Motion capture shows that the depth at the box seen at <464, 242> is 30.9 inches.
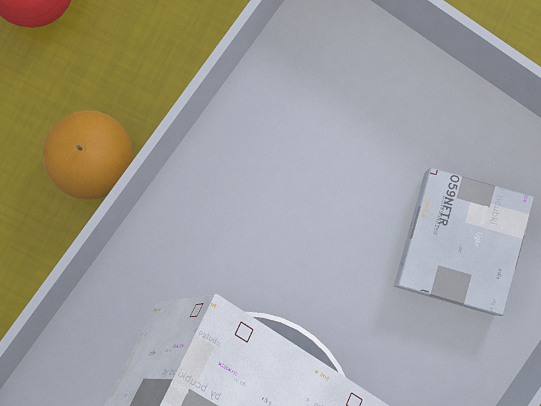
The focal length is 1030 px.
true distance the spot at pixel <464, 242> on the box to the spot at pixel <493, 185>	1.9 inches
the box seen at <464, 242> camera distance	30.9 inches
